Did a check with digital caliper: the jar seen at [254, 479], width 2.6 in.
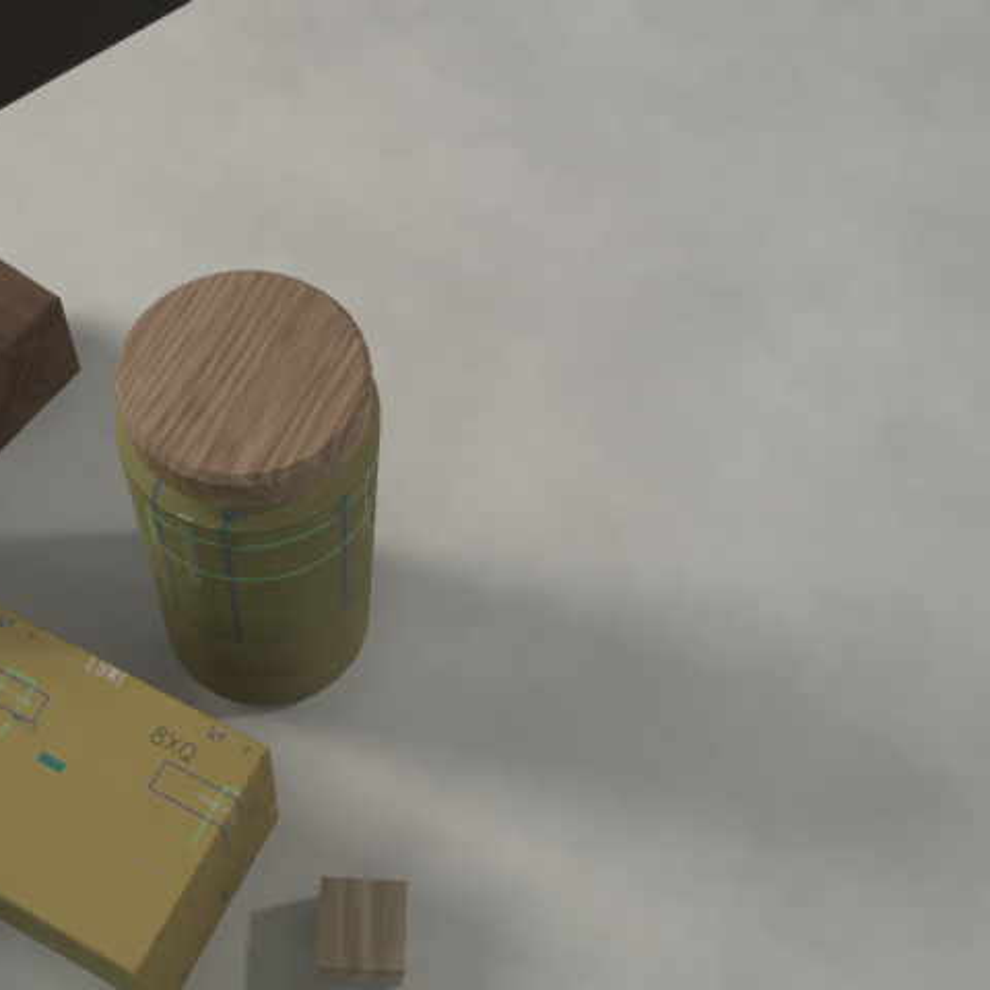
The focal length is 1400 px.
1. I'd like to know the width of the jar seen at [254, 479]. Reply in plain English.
The width across the jar seen at [254, 479] works out to 2.6 in.
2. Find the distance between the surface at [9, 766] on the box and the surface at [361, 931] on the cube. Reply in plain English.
Between the surface at [9, 766] on the box and the surface at [361, 931] on the cube, the distance is 4.5 in.
